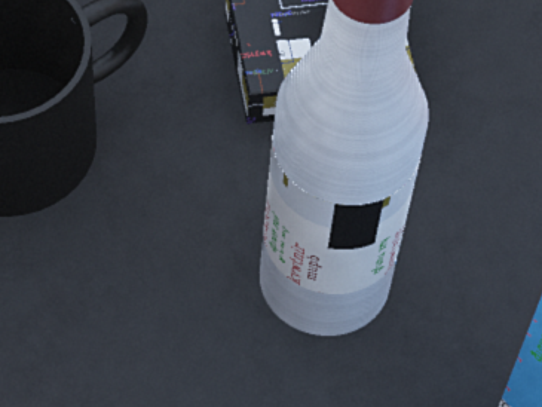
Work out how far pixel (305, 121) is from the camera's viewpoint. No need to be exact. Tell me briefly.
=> Somewhere near 0.67m.
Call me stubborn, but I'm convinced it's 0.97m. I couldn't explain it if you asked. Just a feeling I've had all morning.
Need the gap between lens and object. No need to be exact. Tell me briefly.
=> Estimated at 0.67m.
